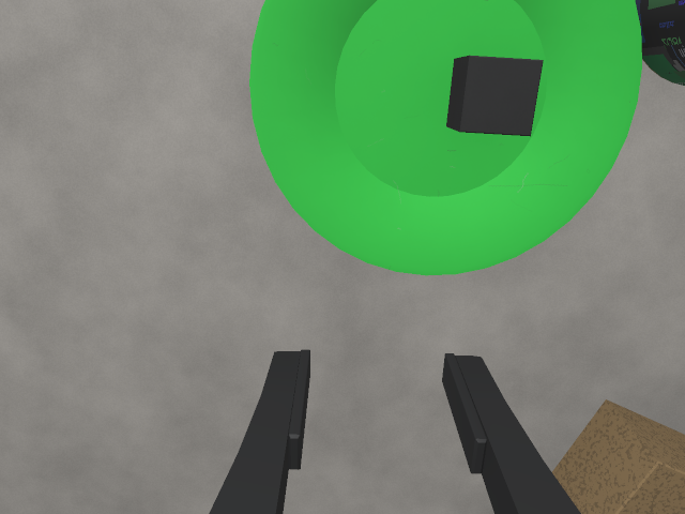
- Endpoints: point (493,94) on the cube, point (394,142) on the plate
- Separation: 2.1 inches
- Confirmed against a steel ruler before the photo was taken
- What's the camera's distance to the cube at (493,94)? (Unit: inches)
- About 8.5 inches.
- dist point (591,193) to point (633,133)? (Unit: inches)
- About 1.5 inches.
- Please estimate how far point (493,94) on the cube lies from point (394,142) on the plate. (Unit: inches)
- 2.1 inches.
